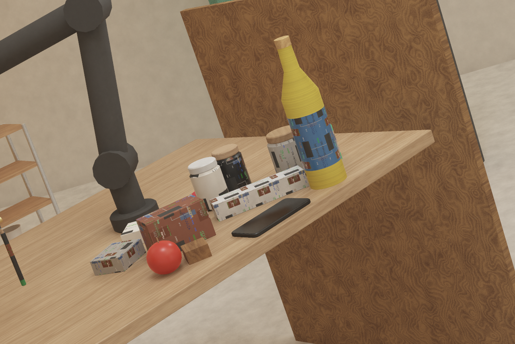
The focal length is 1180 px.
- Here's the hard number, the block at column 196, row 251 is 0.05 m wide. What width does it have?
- 0.05 m
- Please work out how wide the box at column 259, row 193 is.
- Approximately 0.05 m
